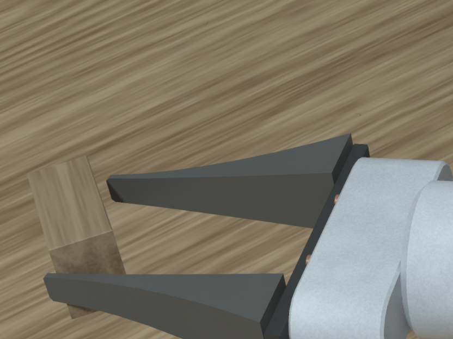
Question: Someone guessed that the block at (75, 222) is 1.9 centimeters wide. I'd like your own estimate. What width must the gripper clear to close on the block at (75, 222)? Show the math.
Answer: Depth ≈ 59.2 cm
Endpoints: (43, 233), (106, 214)
Size in pixels = √((106 − 43)² + (233 − 214)²) = 66 px
Focal length ≈ 1630 px
True size = depth × size in pixels ÷ focal length = 59.2 × 66 ÷ 1630 = 2.4 cm
